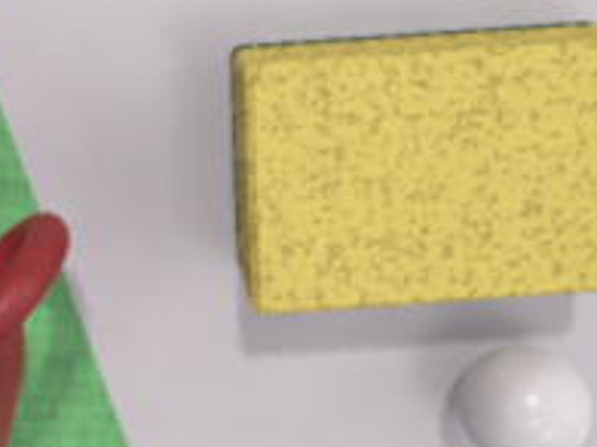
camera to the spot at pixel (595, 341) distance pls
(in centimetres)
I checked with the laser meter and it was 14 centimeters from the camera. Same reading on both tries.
14 centimeters
